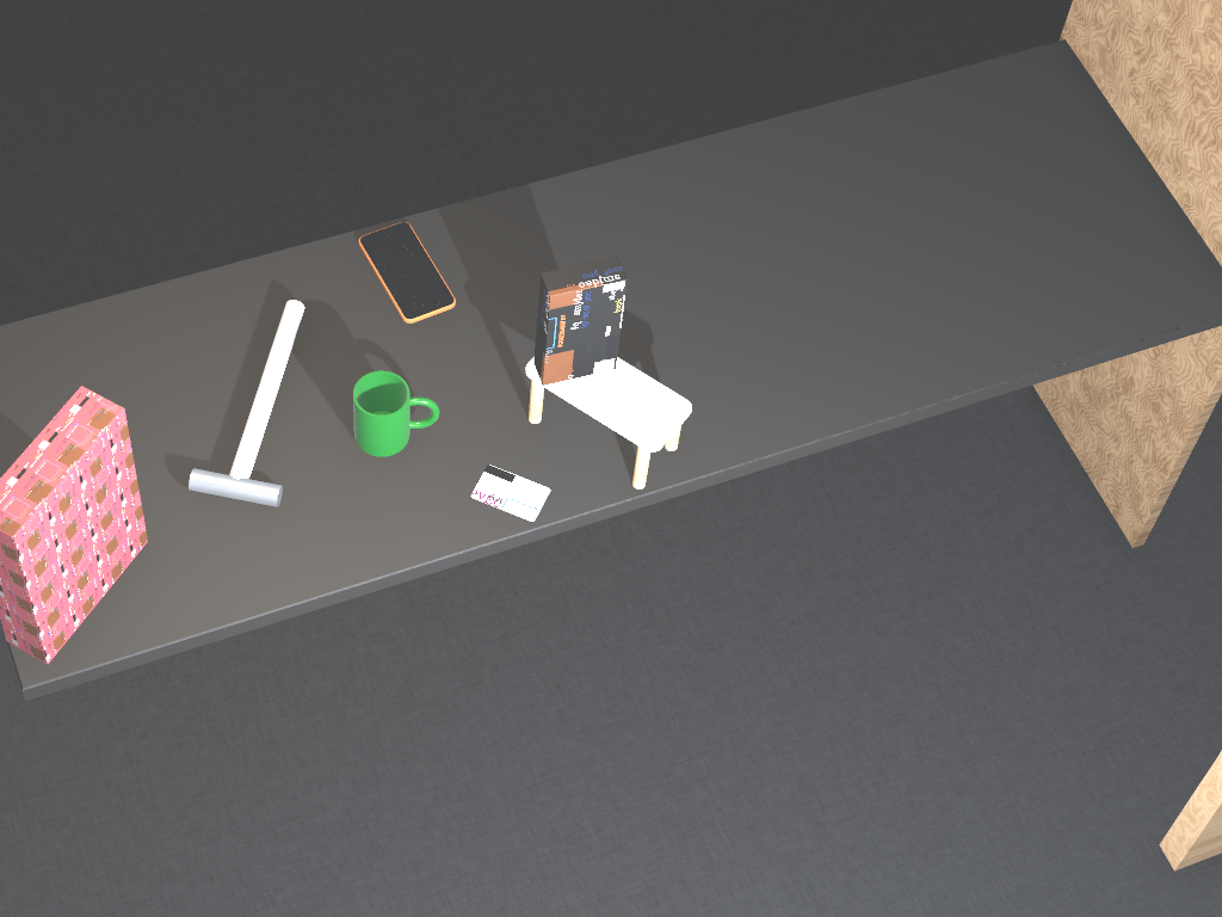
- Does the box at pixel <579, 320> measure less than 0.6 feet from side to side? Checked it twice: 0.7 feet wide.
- No.
